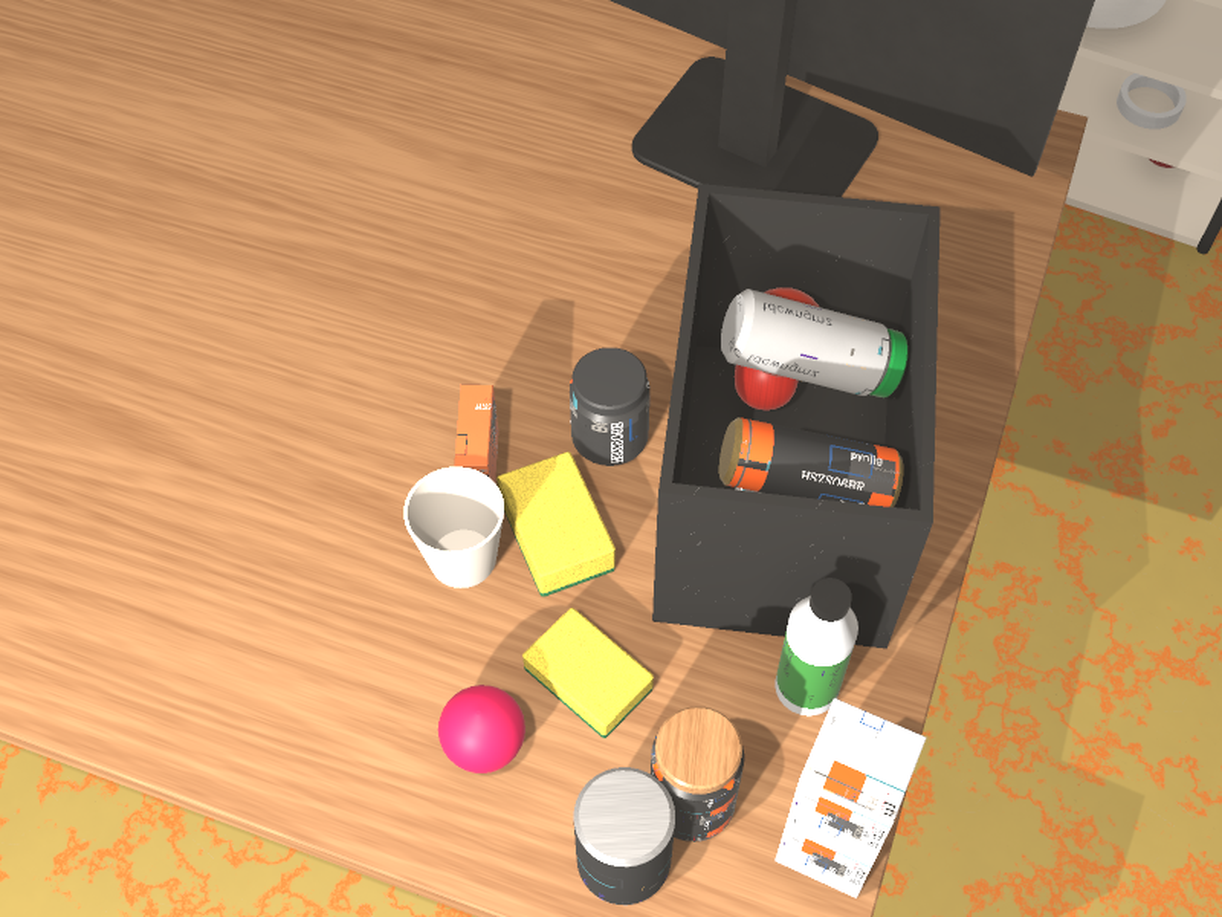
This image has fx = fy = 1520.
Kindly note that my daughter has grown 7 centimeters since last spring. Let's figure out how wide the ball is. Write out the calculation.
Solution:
Depth ~ 119.4 cm
Edge pixels: (439, 729), (524, 729)
Size in pixels = 524 - 439 = 85 px
Actual size = depth * size in pixels / focal length = 119.4 * 85 / 1520 = 6.7 cm
